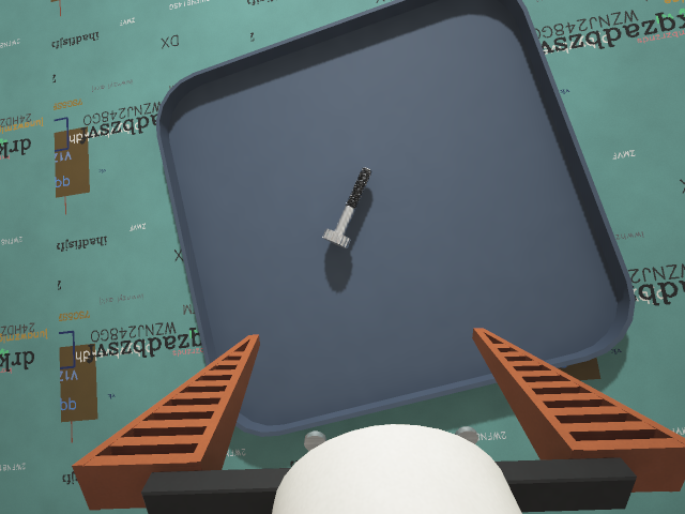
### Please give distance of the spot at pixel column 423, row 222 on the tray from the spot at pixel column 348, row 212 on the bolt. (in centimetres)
5.3

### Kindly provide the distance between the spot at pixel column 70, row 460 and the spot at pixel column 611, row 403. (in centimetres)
34.6

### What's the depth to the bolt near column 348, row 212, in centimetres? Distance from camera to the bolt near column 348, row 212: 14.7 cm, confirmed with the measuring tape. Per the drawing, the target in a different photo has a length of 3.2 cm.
14.7

